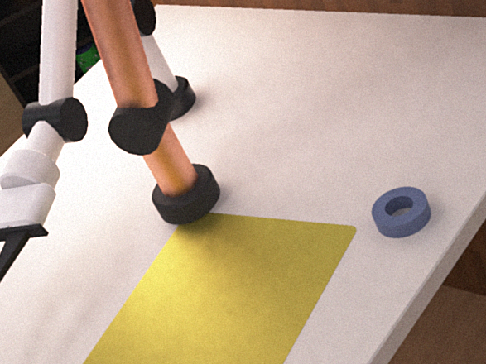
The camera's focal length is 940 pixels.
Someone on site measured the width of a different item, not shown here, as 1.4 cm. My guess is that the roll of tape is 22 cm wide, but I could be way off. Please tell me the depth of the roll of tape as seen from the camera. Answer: around 102.1 cm
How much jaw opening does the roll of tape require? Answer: around 6 cm
